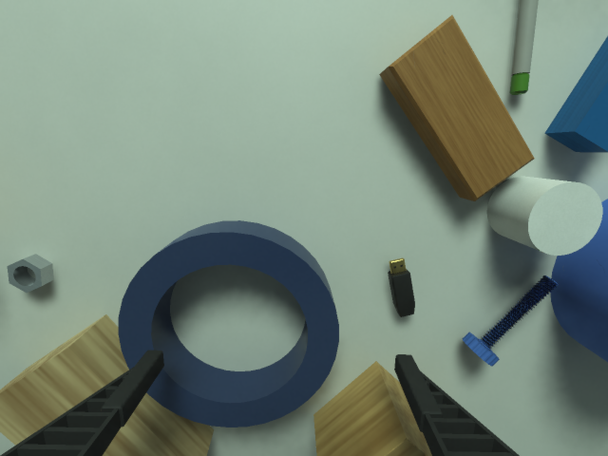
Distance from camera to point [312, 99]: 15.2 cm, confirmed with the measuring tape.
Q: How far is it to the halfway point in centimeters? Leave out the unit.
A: 7.6
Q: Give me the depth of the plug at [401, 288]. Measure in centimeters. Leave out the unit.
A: 16.8
